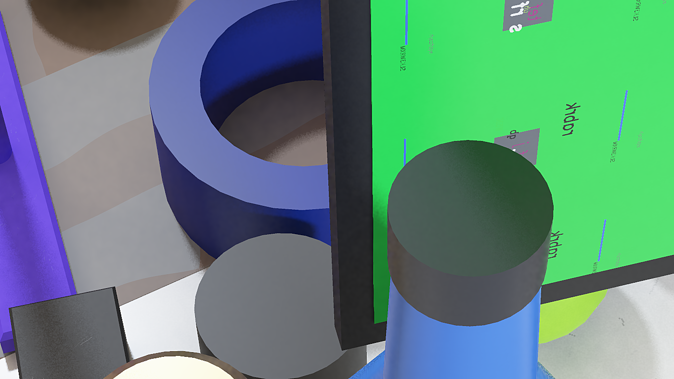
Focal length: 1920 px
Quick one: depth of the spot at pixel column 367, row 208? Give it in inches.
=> 18.4in
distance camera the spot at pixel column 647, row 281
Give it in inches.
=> 27.2in
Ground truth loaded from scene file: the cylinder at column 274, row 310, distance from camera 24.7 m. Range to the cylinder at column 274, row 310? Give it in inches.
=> Roughly 24.7in. The 24.7 m figure must have the wrong number or unit.
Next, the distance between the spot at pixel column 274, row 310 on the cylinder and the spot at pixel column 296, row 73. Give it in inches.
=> 5.6in
